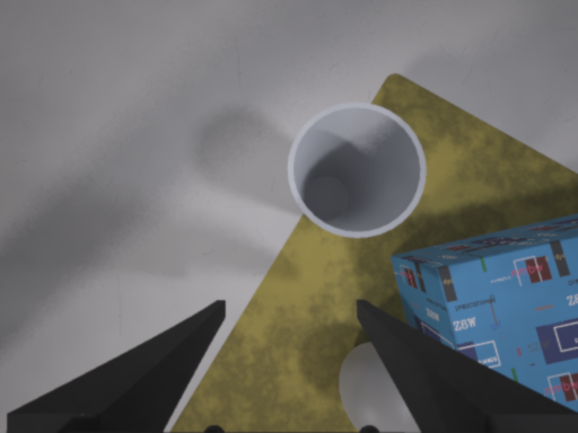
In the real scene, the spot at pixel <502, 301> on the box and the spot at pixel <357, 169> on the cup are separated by 0.131 m, point to point.
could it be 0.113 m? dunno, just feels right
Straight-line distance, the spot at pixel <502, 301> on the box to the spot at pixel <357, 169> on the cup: 0.131 m.
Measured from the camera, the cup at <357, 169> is 0.179 m away.
